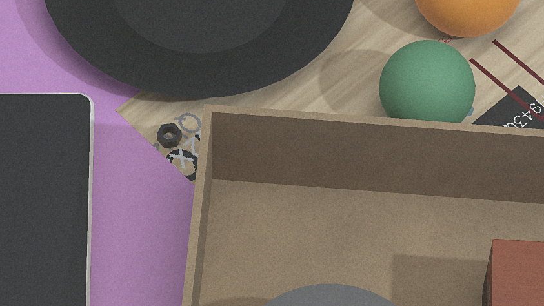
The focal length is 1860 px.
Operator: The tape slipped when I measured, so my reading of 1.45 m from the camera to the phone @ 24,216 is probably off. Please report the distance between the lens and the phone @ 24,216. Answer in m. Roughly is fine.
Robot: Approx. 1.07 m
